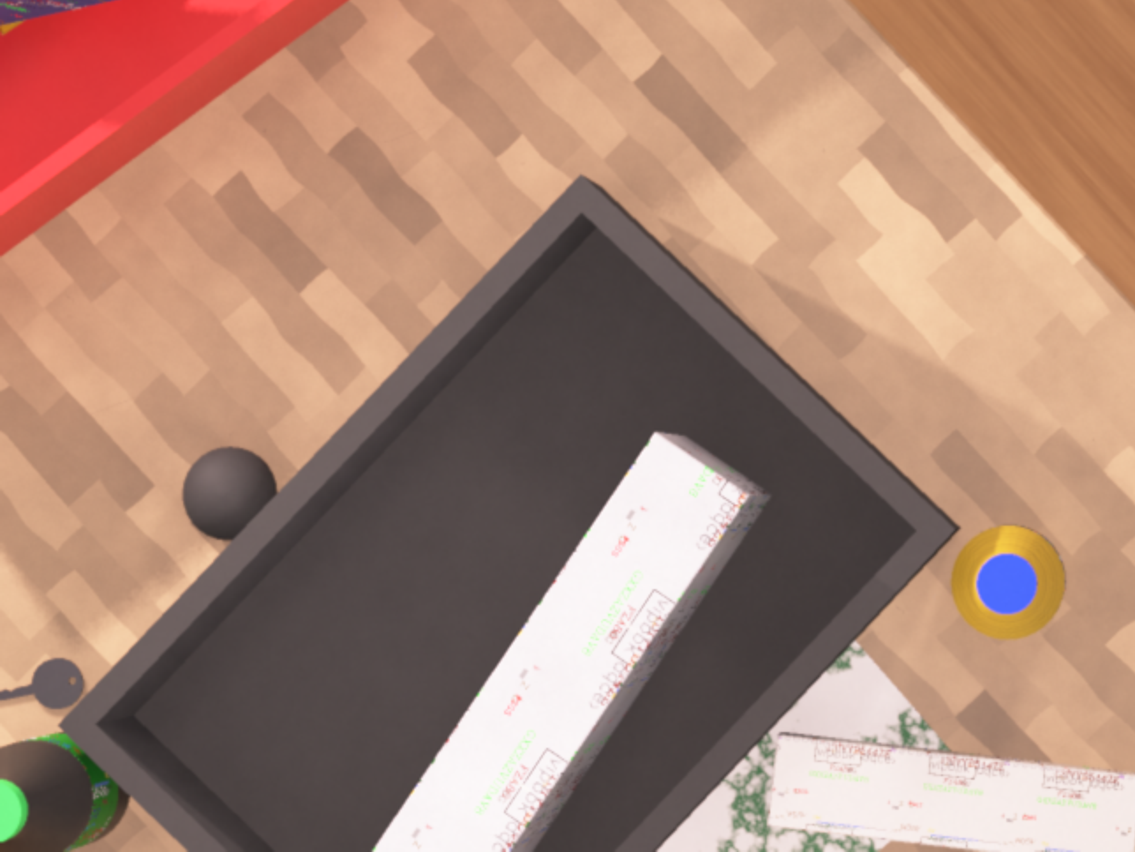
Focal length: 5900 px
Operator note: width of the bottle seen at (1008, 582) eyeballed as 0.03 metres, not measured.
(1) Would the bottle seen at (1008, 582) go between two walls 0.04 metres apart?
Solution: No.
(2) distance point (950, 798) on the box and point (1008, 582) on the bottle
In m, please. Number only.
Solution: 0.15
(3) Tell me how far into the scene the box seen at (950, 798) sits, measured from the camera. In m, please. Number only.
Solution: 3.03
